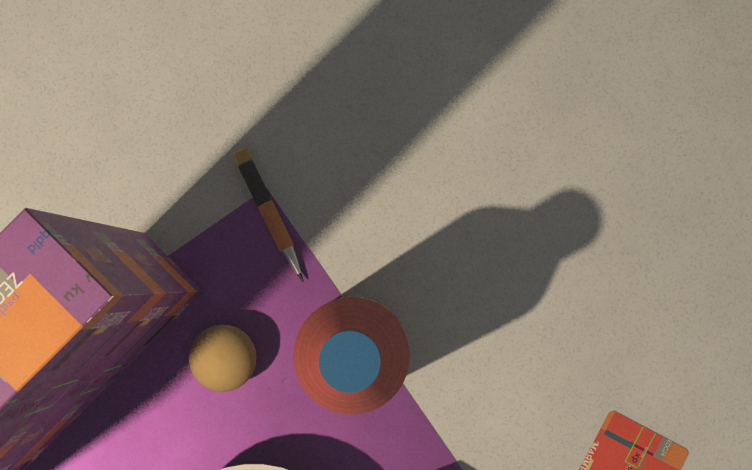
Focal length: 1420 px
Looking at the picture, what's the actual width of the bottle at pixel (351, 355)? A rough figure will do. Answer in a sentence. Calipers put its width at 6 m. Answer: I think there's been a mix-up: it looks like 6cm, not 6 m.
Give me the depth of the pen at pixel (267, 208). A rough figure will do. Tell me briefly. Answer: Roughly 86cm from the viewpoint.
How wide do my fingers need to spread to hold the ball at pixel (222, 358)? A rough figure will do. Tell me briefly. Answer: About 4cm across.
